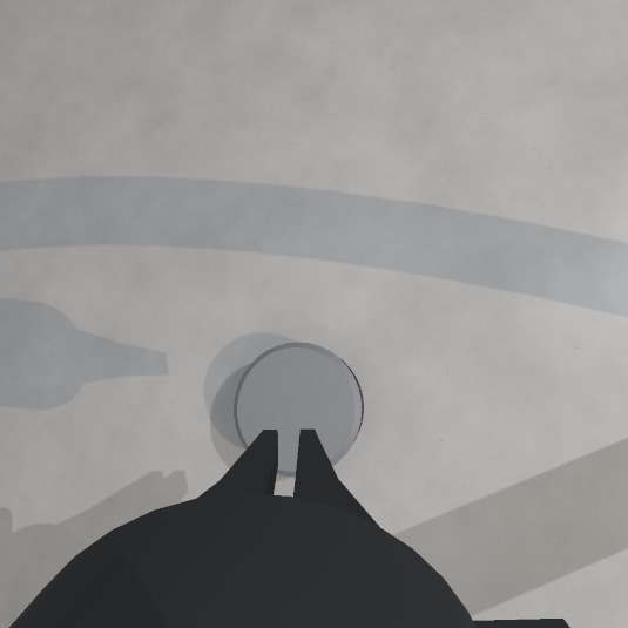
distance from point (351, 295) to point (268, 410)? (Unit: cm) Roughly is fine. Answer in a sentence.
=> The vector from point (351, 295) to point (268, 410) has a length of 10 cm.
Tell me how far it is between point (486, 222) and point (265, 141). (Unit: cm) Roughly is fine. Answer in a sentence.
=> The direct distance between point (486, 222) and point (265, 141) works out to 19 cm.
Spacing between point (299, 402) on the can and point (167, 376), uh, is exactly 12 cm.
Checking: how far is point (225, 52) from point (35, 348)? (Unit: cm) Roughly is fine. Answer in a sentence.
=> Measured in 3D, the distance from point (225, 52) to point (35, 348) is 31 cm.
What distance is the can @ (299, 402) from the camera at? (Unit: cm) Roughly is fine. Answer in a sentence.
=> The range from the camera to the can @ (299, 402) is 24 cm.
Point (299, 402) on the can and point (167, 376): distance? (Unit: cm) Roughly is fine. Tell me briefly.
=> Straight-line distance, point (299, 402) on the can to point (167, 376): 12 cm.
